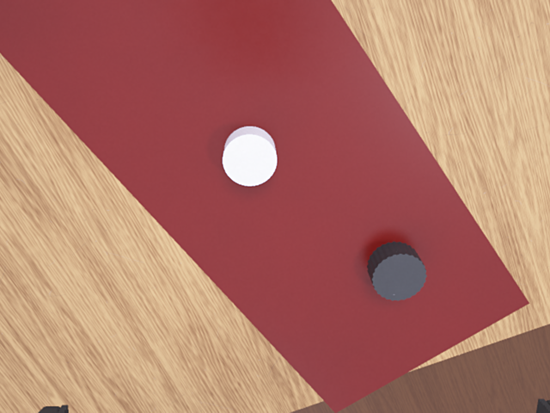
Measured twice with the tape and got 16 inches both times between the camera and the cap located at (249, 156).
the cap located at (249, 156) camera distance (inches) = 16
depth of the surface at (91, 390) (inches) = 21
